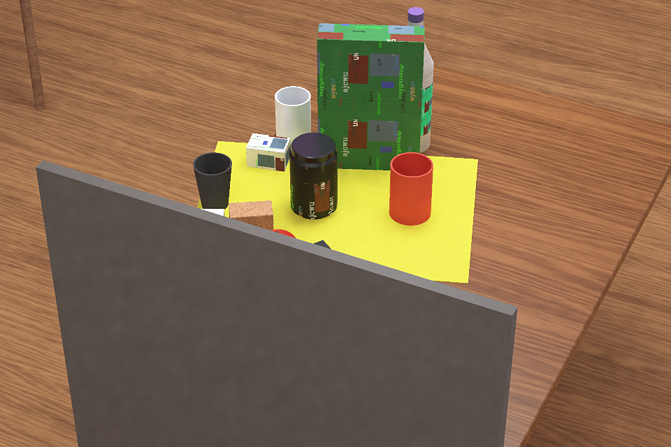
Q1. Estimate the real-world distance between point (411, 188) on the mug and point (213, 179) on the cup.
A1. It comes to 1.2 feet.

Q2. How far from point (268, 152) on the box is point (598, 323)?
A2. Roughly 3.3 feet in a straight line.

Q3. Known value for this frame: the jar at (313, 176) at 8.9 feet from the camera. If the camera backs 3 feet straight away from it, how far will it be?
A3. That would be 11.9 feet.

